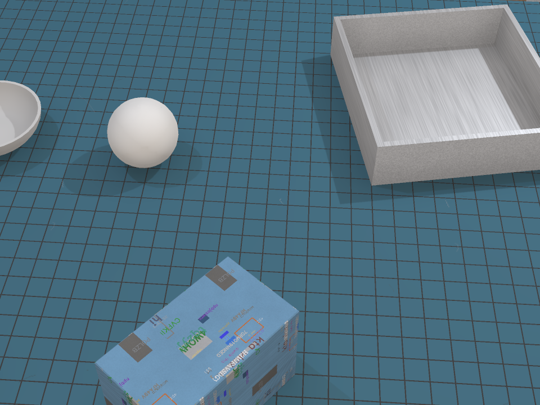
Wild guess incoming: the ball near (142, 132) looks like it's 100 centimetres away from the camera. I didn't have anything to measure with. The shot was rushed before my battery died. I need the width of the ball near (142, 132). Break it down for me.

Depth: about 72.4 cm
Opposite edges: (117, 107), (167, 157)
Span in the image = sqrt((167 - 117)^2 + (157 - 107)^2) = 71 px
Focal length: about 780 px
Actual span = depth * span in the image / focal length = 72.4 * 71 / 780 = 6.6 cm
